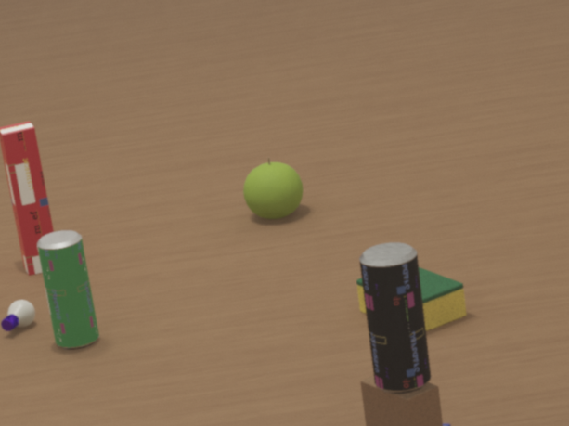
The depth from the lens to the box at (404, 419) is 186 cm.
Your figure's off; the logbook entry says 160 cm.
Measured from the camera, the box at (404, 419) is 160 cm away.
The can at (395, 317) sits 157 cm from the camera.
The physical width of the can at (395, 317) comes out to 4 cm.
